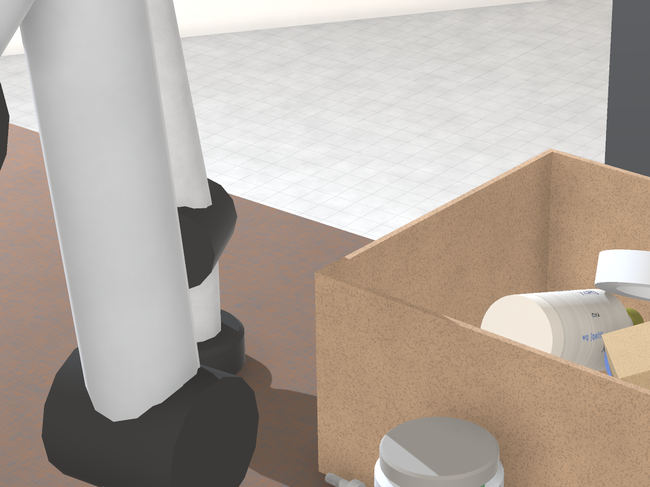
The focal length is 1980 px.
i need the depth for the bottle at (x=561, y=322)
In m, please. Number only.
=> 1.42
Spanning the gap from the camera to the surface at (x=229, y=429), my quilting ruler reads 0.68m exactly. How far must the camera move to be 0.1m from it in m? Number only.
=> 0.58
